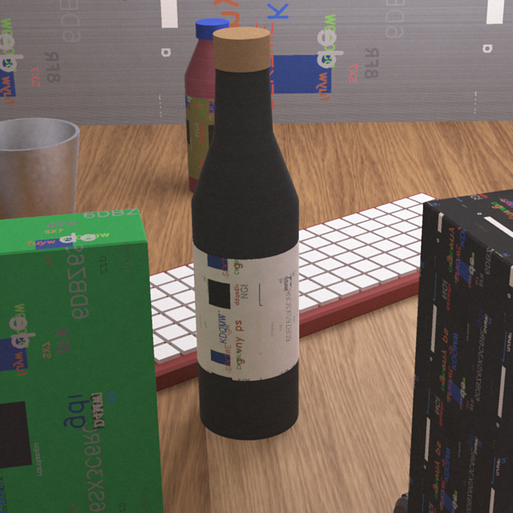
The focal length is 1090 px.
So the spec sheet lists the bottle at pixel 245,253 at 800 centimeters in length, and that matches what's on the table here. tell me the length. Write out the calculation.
800 centimeters can't be right, so I'll go by the picture.
Distance ≈ 60.5 cm
Edge pixels: (244, 27), (244, 440)
Apparent span = 440 - 27 = 413 px
Actual span = distance · apparent span / focal length = 60.5 · 413 / 1090 = 22.9 cm
